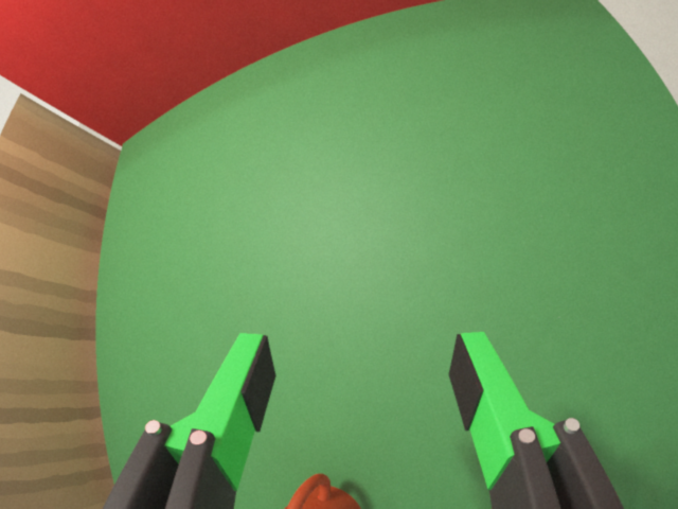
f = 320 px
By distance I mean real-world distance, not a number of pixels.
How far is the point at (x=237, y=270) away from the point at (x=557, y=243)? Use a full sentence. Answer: The 3D distance between the point at (x=237, y=270) and the point at (x=557, y=243) comes to 12.7 in.
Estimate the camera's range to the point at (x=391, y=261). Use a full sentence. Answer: In camera coordinates, the point at (x=391, y=261) has a depth of 11 in.
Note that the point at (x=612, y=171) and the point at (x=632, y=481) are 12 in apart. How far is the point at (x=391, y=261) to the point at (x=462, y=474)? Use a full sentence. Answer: The direct distance between the point at (x=391, y=261) and the point at (x=462, y=474) works out to 8.2 in.
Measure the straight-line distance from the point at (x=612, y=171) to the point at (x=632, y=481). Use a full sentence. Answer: Going straight from the point at (x=612, y=171) to the point at (x=632, y=481) covers 12 in.
